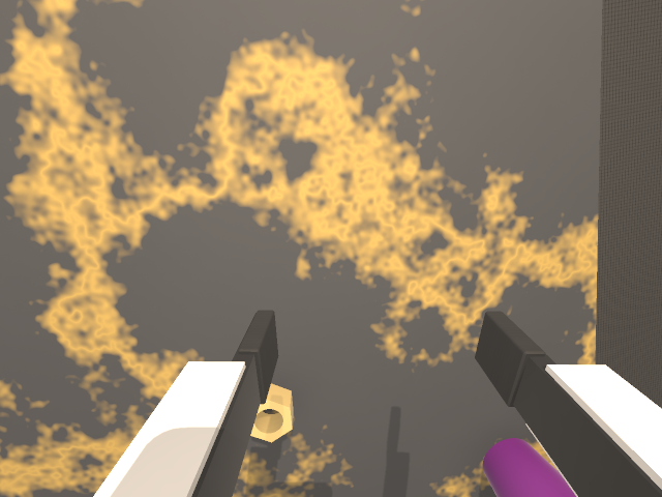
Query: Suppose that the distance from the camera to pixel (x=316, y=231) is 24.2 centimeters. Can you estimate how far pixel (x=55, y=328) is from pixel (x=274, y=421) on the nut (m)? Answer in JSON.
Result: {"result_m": 0.223}
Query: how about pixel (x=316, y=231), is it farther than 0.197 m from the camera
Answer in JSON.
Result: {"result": true}
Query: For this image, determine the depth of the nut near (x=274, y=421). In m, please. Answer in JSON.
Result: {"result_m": 0.265}
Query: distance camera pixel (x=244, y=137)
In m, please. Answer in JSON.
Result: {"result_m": 0.221}
